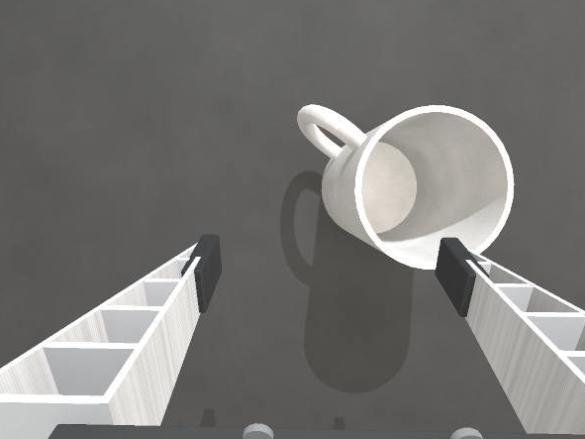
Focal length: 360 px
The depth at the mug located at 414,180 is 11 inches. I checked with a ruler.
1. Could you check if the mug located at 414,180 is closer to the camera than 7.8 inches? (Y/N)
N
